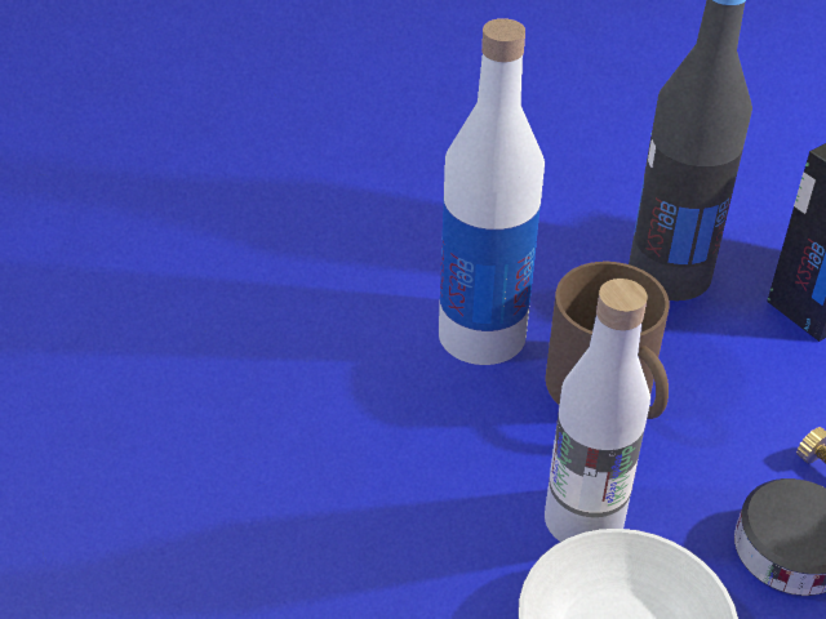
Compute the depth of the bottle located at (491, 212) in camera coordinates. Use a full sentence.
The range from the camera to the bottle located at (491, 212) is 37.9 inches.
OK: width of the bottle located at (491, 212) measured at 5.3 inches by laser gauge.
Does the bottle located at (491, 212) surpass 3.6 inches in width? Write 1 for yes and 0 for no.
1
